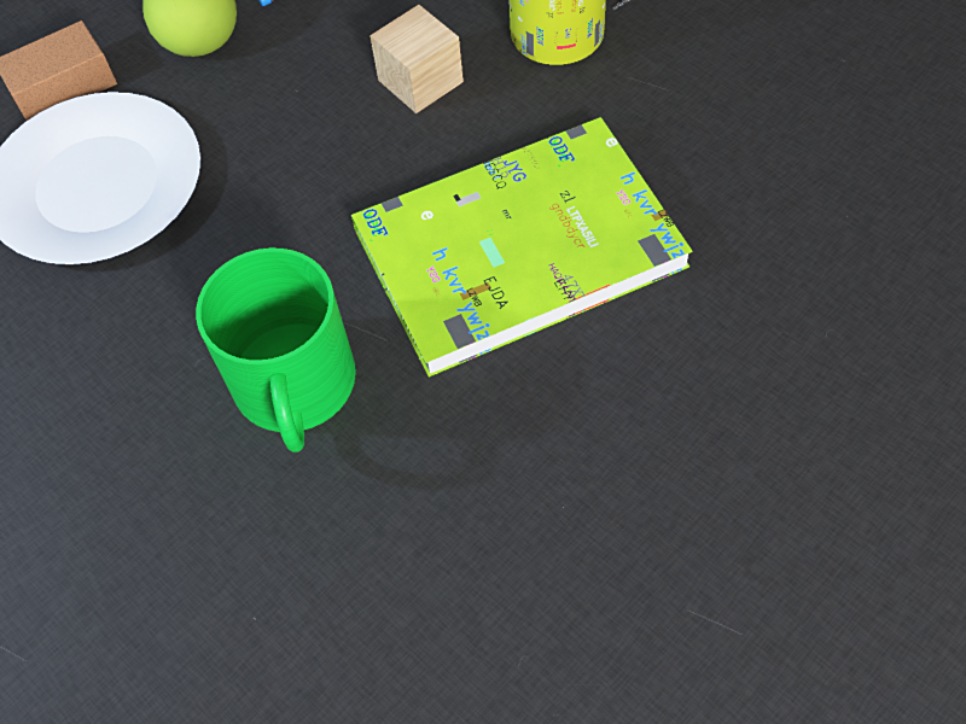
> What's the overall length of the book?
Approx. 20.8 cm
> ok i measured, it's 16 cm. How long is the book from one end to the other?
16 cm
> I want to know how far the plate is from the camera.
Approx. 70.5 cm
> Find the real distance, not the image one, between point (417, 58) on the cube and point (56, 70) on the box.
Approx. 22.5 cm
